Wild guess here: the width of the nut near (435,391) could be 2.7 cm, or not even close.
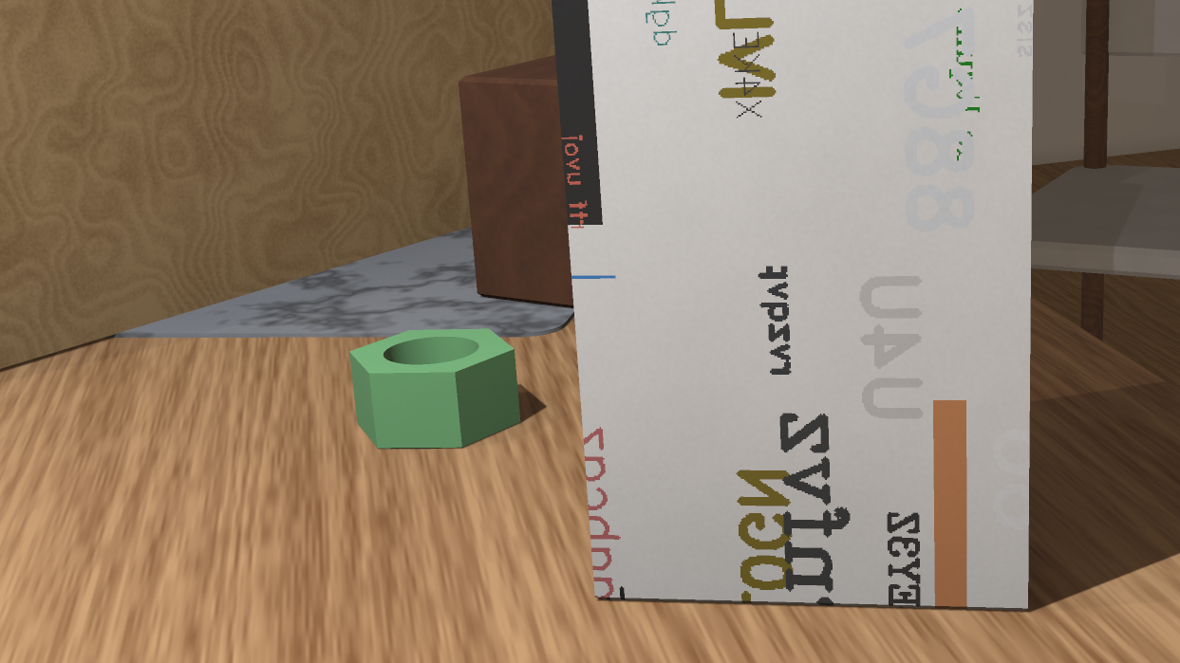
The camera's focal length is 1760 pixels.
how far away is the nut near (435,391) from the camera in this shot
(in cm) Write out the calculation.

Actual size: about 3.5 cm
Opposite edges: (354, 396), (516, 382)
Apparent size = sqrt((516 - 354)^2 + (396 - 382)^2) = 163 px
Depth = focal length * actual size / apparent size = 1760 * 3.5 / 163 = 37.8 cm
